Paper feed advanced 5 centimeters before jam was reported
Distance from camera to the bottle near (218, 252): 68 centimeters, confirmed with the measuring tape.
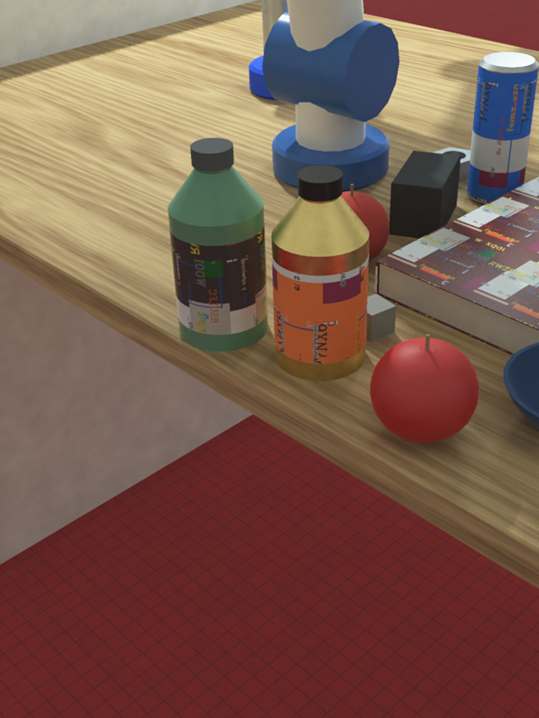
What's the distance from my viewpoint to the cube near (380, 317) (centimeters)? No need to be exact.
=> 72
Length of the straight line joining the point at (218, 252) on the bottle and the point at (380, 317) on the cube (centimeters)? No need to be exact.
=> 14
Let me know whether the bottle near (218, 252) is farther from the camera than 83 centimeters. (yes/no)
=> No
